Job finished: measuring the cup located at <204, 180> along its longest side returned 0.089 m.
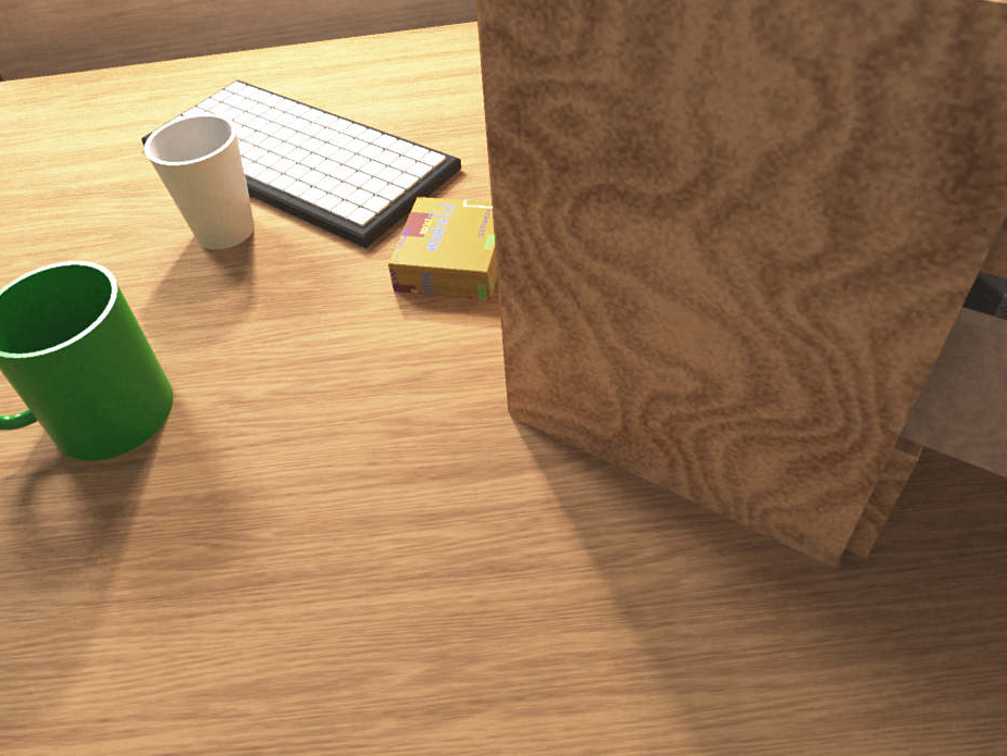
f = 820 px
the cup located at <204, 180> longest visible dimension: 0.089 m
